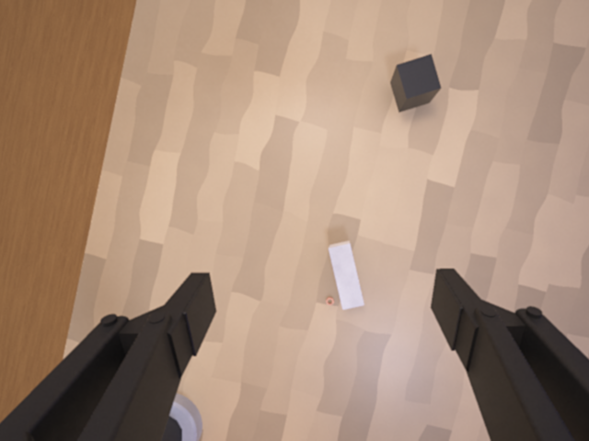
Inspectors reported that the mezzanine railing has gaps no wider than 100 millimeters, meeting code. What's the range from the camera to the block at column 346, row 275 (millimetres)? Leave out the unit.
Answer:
386
